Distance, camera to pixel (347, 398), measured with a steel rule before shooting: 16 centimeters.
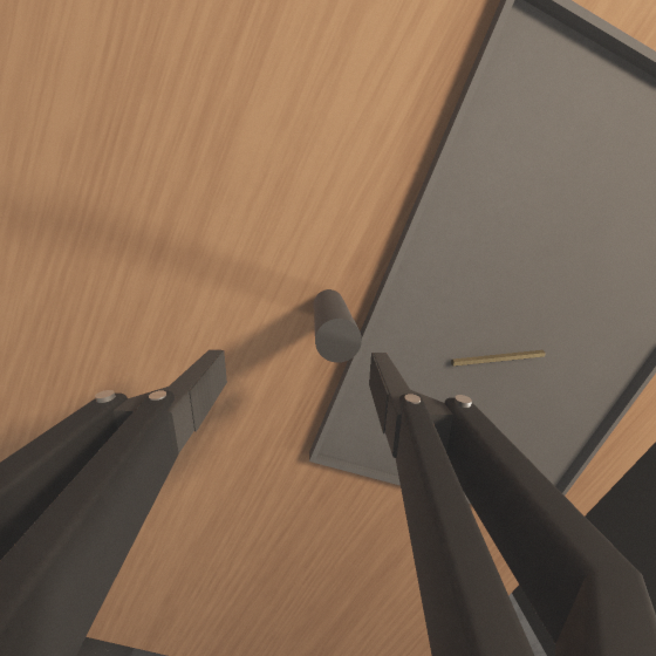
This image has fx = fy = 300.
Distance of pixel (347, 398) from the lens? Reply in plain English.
The camera is 16 centimeters from pixel (347, 398).
